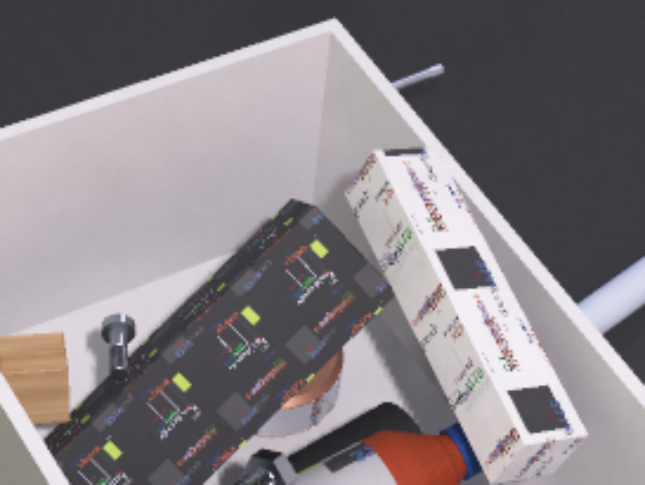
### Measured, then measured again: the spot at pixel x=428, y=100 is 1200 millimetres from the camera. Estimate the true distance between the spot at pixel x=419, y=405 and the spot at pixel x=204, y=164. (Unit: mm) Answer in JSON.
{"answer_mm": 156}

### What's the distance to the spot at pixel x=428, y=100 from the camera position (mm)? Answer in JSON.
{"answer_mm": 1200}

